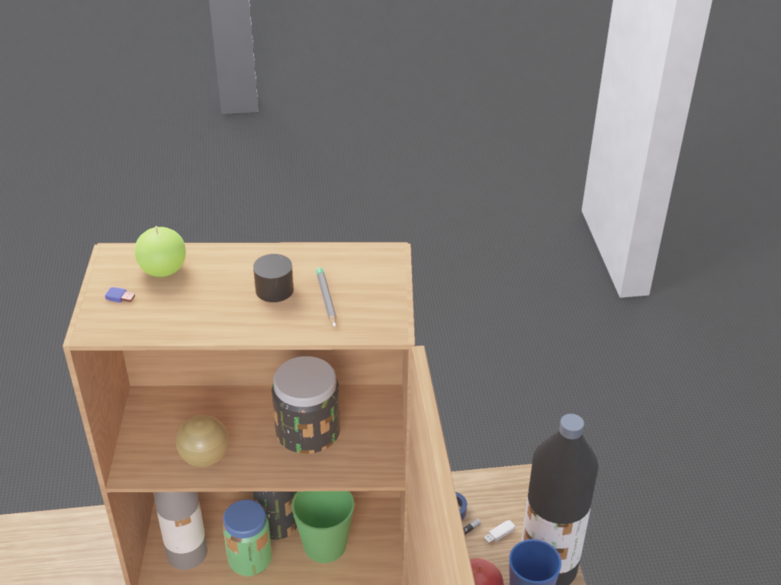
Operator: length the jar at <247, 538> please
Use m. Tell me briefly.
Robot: Roughly 0.11 meters.
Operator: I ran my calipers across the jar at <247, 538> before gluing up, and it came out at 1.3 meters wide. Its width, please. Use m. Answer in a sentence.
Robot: It looks closer to 0.06 meters, so I'd double-check that 1.3 meters.
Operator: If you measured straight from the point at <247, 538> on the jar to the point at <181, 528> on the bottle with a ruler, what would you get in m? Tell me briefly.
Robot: Around 0.09 meters, point to point.
